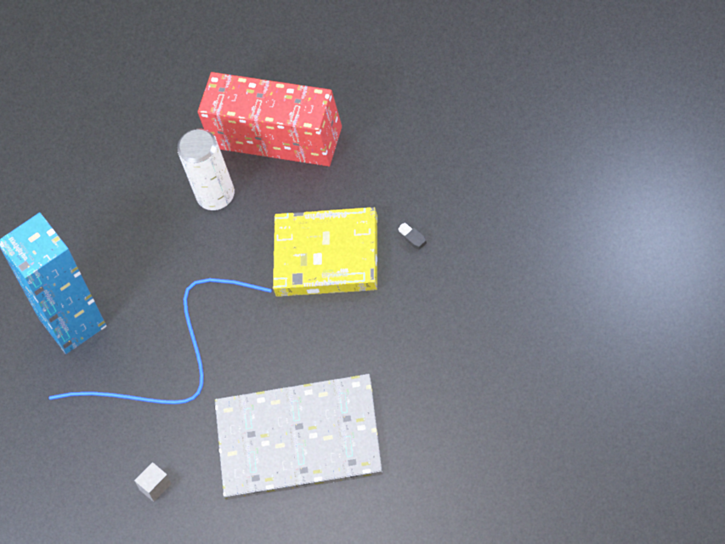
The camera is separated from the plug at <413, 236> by 3.5 m.
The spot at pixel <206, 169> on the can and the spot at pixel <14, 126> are 0.4 m apart.
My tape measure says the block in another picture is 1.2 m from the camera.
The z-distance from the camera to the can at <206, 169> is 3.5 m.
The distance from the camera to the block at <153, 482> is 3.4 m.
